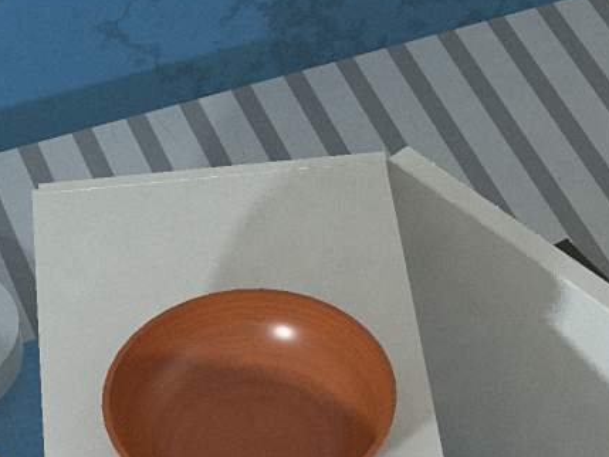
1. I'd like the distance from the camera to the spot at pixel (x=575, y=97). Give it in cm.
157.2
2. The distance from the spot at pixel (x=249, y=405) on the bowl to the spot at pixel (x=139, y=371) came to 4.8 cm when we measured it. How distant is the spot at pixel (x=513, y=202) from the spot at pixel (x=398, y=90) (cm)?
11.5
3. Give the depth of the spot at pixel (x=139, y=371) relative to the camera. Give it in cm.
99.6
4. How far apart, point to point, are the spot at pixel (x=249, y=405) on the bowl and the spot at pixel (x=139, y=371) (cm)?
4.8
